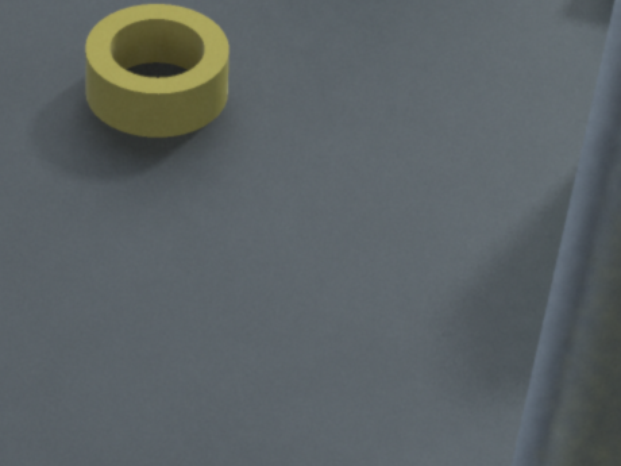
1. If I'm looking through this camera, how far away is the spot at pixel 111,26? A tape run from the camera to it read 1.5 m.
1.5 m.
